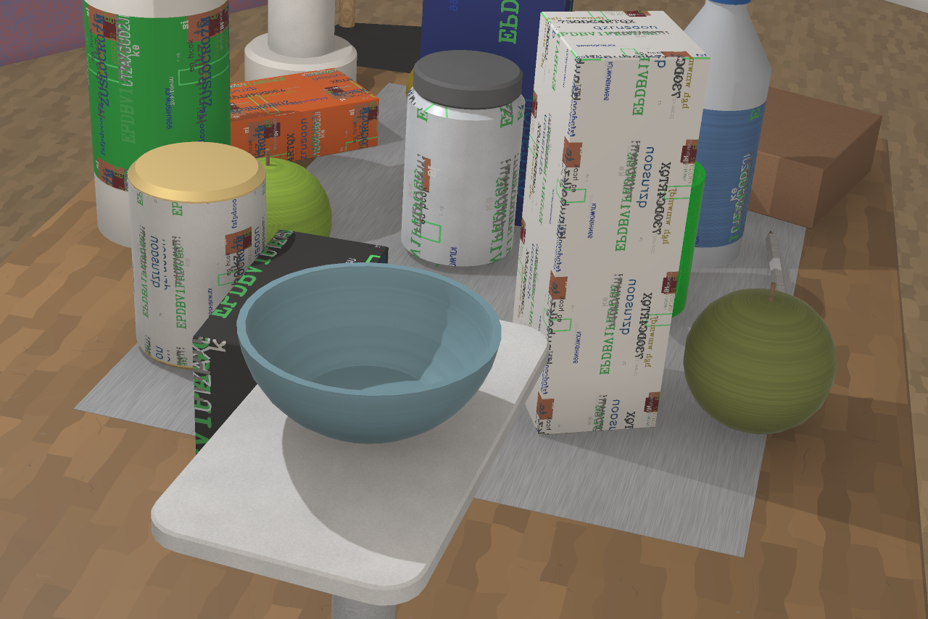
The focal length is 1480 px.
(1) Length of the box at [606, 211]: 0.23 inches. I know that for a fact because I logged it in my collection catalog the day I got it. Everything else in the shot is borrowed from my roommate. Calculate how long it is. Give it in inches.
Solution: It looks closer to 8.7 inches, so I'd double-check that 0.23 inches.
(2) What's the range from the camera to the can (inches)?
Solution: about 30.8 inches
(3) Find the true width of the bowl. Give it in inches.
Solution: about 3.4 inches
